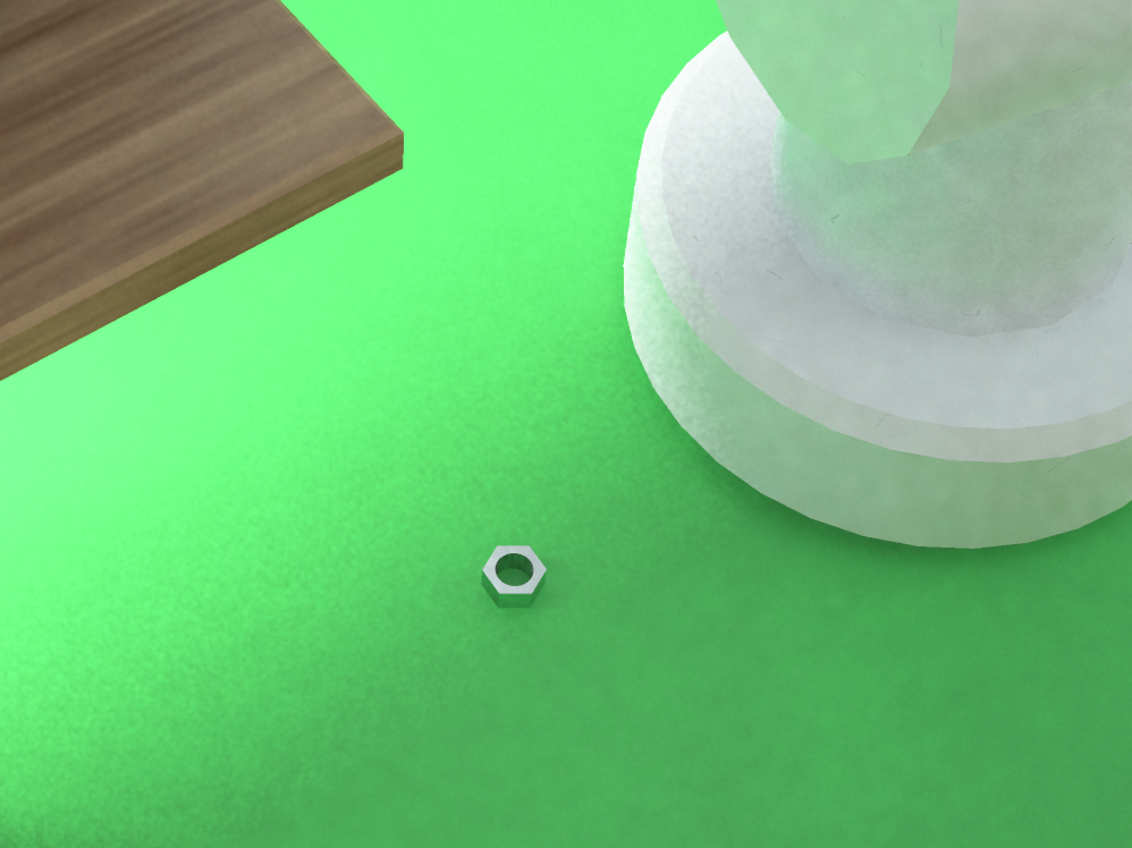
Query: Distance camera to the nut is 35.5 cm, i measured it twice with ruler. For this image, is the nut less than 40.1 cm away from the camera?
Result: Yes
